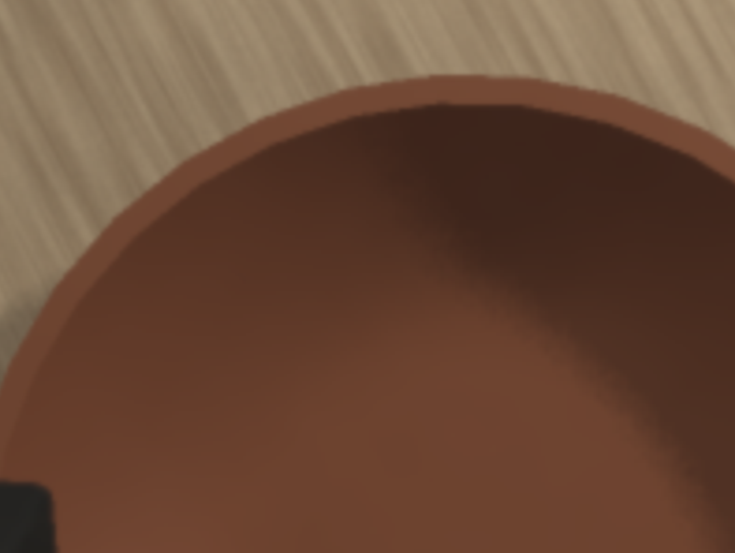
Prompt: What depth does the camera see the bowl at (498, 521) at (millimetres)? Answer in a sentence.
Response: Its depth is about 195 mm.

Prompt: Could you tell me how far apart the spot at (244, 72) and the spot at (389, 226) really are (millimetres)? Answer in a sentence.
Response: I'd say 28 mm.

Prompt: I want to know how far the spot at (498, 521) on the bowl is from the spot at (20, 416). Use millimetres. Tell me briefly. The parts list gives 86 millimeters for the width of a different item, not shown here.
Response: About 53 mm apart.

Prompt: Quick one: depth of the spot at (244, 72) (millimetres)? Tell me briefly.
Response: Estimated at 205 mm.

